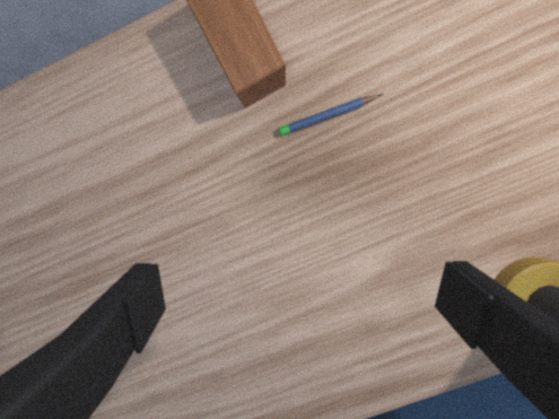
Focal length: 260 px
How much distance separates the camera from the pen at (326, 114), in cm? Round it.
26 centimetres
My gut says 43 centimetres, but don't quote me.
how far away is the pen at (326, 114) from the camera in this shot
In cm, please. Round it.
26 centimetres
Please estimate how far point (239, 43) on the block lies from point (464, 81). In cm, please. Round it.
23 centimetres
